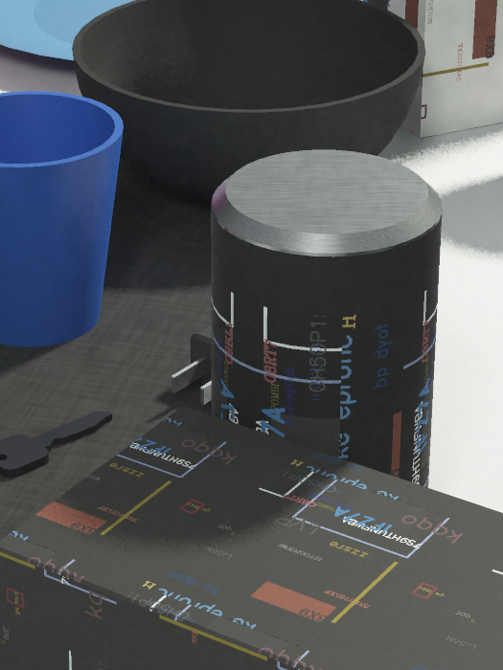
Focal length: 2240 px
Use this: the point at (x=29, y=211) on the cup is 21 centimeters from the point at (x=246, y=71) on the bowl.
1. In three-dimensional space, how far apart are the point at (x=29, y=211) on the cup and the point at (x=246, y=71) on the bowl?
21 centimeters
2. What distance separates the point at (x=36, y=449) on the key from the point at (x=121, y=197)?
18.9 centimeters
